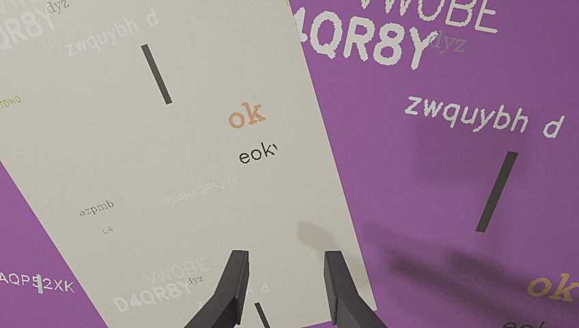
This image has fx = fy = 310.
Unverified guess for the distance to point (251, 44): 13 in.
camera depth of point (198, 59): 7.1 in
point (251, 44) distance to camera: 6.9 in
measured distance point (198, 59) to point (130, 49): 1.6 in
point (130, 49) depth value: 7 in
